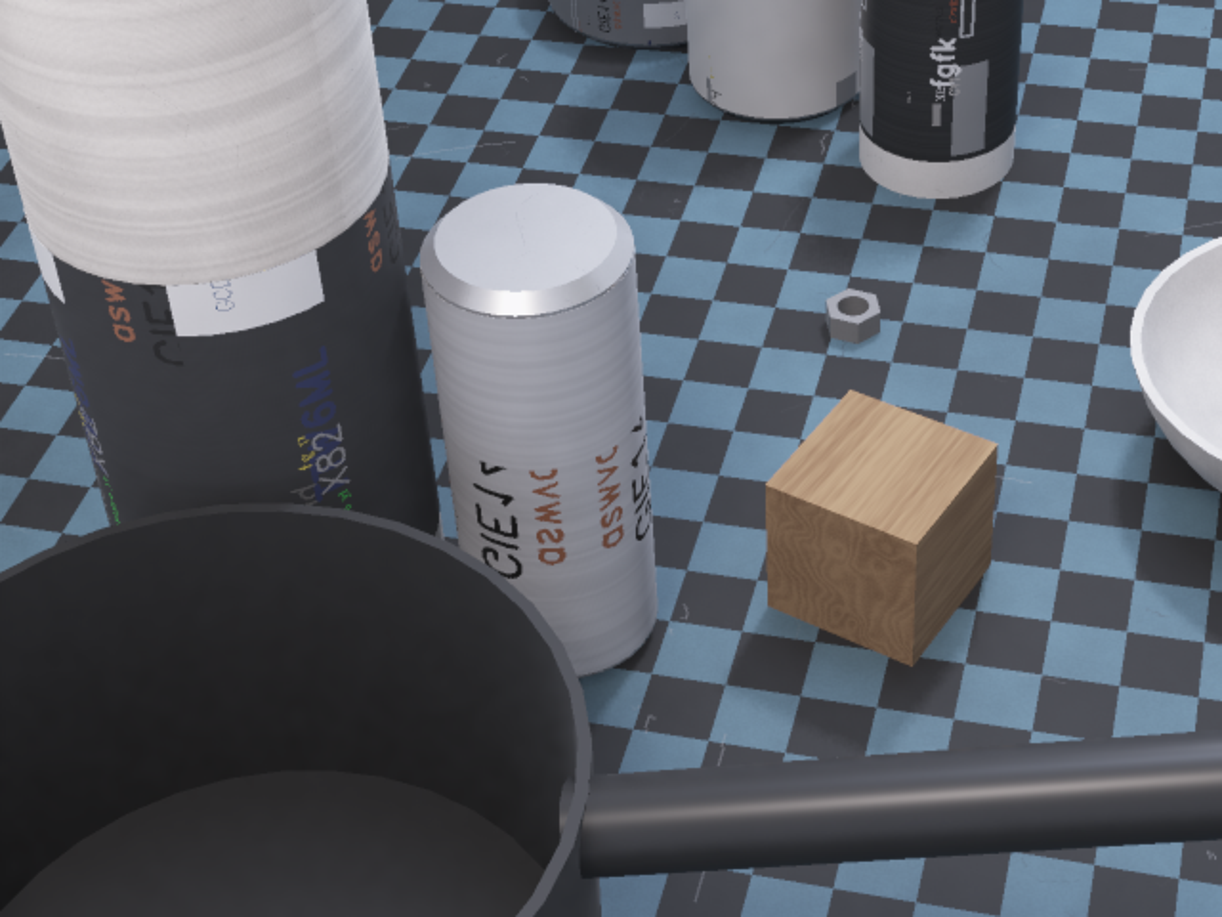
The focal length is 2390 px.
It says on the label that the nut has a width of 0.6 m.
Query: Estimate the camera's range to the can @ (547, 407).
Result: 23.1 inches.
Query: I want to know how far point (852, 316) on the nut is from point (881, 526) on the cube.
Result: 5.6 inches.
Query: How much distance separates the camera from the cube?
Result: 24.7 inches.
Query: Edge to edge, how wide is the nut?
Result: 0.6 m can't be right. It looks like about 0.6 inches.
